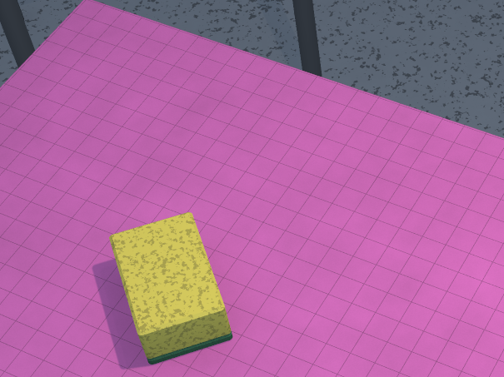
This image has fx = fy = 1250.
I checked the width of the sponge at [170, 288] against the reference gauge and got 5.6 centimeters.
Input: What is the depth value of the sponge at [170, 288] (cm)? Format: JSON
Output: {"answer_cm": 79.8}
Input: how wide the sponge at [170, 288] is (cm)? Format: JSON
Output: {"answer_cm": 5.6}
